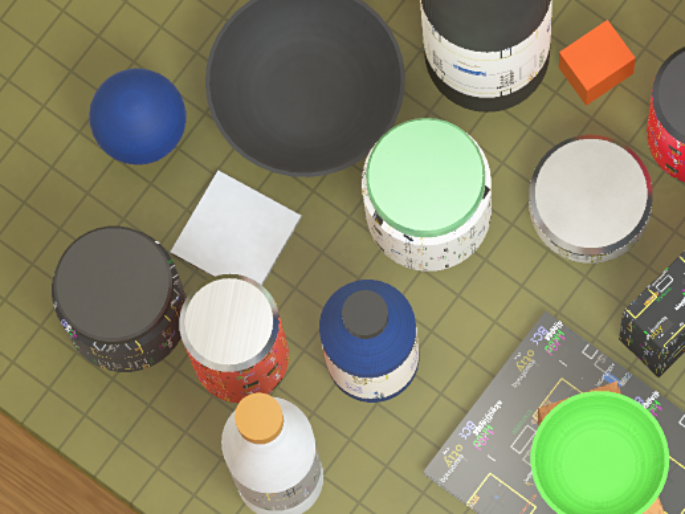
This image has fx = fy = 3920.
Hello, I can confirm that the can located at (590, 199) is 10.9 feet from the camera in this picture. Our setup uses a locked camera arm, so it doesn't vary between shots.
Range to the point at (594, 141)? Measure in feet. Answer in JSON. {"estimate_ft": 10.9}
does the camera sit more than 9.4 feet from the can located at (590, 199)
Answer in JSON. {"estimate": true}
